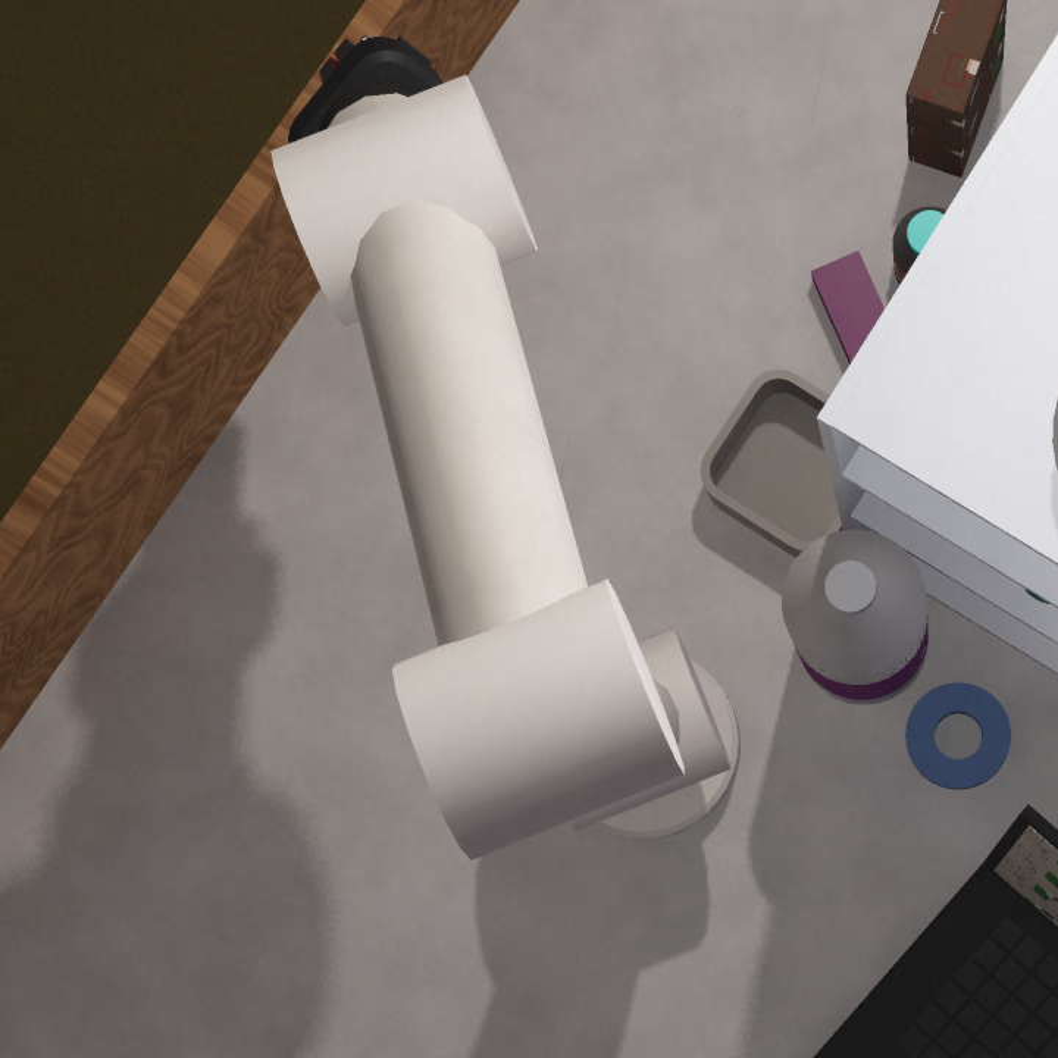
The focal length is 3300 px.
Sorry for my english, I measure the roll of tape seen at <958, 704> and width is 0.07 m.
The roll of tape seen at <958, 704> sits 2.21 m from the camera.
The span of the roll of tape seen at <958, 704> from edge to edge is 0.07 m.
